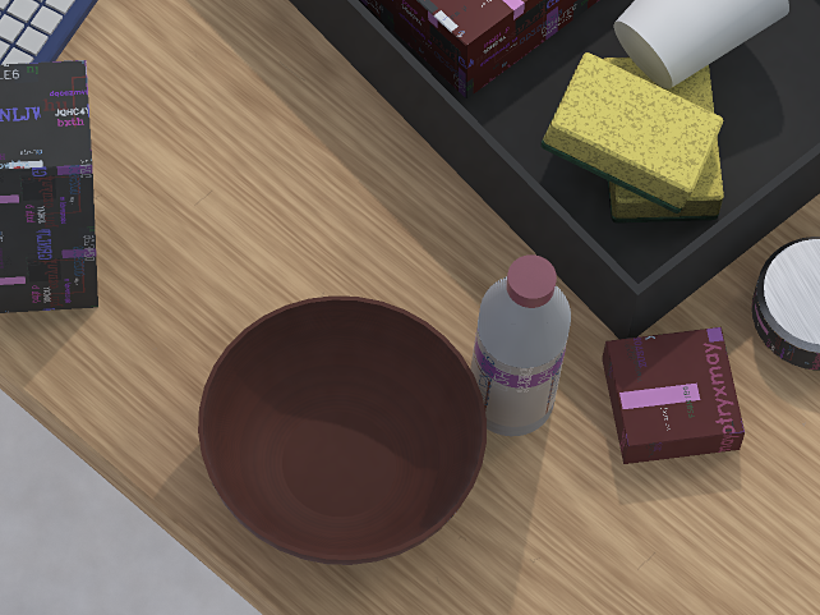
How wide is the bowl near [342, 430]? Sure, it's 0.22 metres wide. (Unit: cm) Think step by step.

Physical size ~ 22.0 cm (from the question)
So the width is 22.0 cm.
